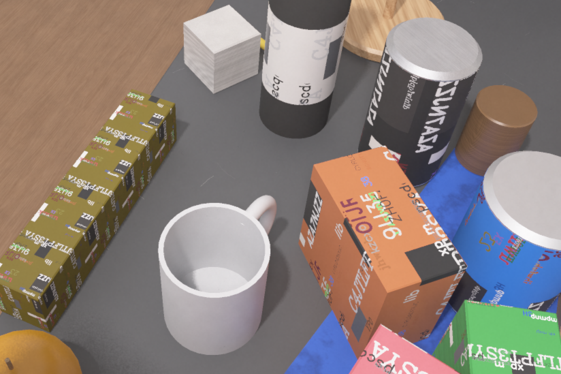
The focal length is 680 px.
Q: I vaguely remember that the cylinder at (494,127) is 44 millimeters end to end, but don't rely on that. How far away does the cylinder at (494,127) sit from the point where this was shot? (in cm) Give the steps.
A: Actual span ~ 7.3 cm
Opposite edges: (473, 172), (515, 88)
Span in pixels = sqrt((515 - 473)**2 + (172 - 88)**2) = 94 px
Distance = focal length * actual span / span in pixels = 680 * 7.3 / 94 = 52.8 cm
